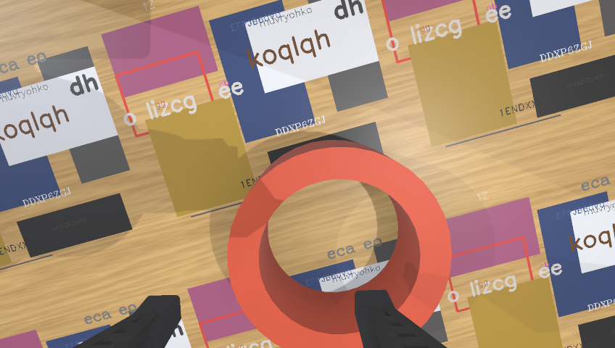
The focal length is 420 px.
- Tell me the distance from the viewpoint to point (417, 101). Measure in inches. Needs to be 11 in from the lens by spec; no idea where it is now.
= 9
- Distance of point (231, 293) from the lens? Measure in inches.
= 10
